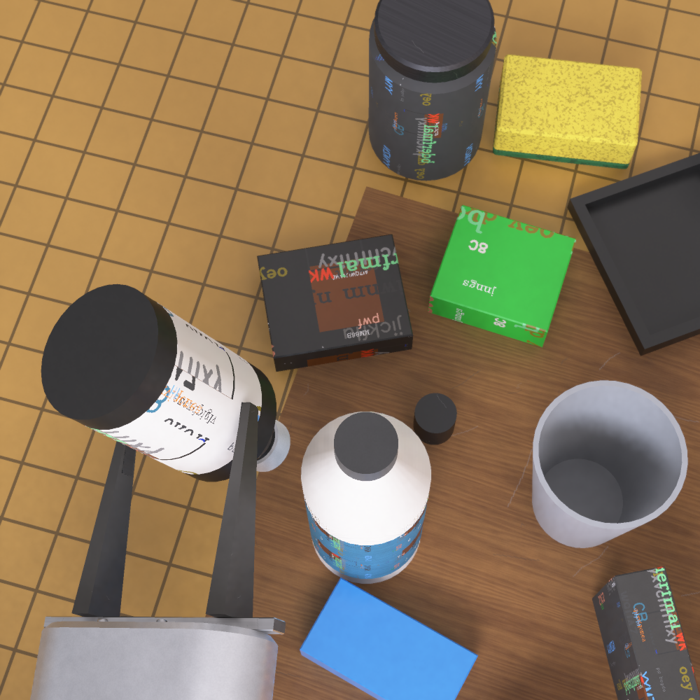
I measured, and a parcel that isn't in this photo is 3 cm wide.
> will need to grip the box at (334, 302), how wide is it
9 cm
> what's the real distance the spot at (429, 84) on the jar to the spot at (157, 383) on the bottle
27 cm
